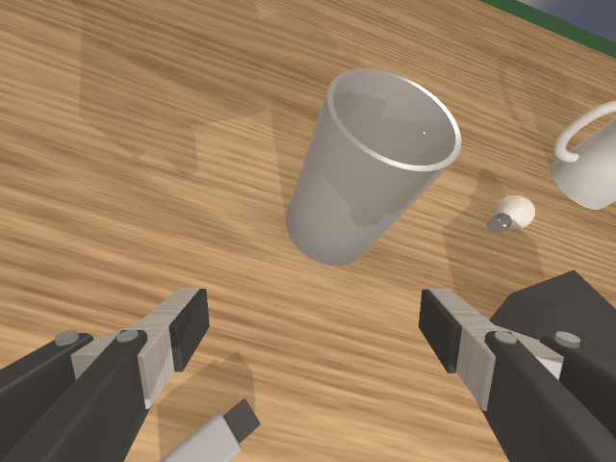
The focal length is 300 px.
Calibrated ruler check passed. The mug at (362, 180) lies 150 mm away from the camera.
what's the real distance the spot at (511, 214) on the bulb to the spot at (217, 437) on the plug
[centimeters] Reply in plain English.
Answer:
It comes to 29.7 centimetres.
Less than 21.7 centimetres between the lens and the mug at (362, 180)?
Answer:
Yes.
